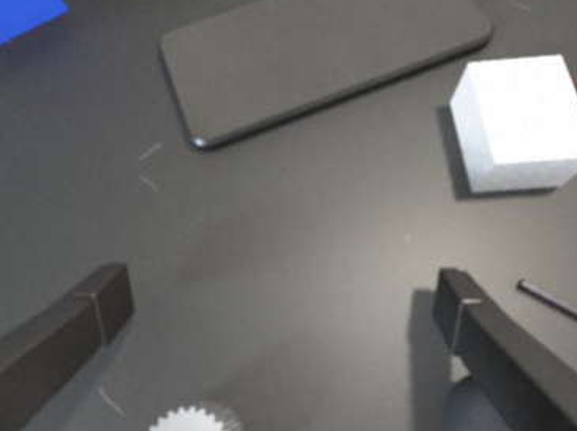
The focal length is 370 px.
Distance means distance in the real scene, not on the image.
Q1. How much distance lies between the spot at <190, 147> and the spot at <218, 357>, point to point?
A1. 9.5 cm

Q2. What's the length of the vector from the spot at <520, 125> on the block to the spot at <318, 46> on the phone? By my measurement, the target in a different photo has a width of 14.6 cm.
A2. 9.9 cm

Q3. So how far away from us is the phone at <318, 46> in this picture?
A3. 18.4 cm

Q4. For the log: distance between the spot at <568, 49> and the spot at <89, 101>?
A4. 24 cm

